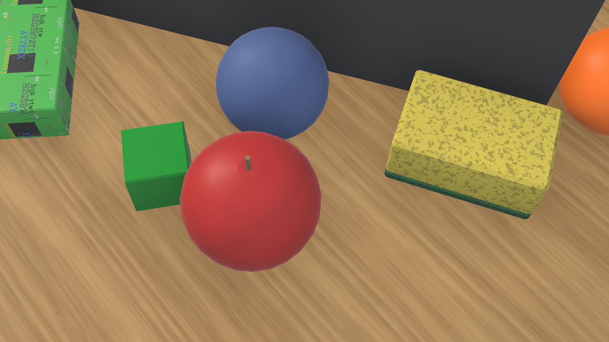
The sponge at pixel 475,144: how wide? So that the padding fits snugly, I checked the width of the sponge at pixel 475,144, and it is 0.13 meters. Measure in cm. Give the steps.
Real size = 13.0 cm, as given
No estimate is needed, so the answer is 13.0 cm.
